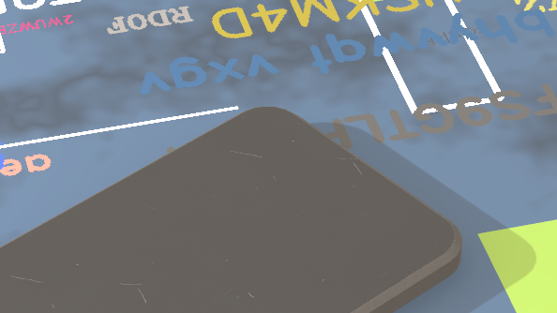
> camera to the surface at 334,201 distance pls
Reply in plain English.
603 millimeters or so.
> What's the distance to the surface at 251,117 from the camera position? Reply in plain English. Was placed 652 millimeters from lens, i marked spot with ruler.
Based on your figure, 652 millimeters.
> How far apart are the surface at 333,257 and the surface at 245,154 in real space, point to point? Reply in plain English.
I get 47 millimeters.
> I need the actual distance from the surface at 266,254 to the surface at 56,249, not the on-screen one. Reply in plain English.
I get 53 millimeters.
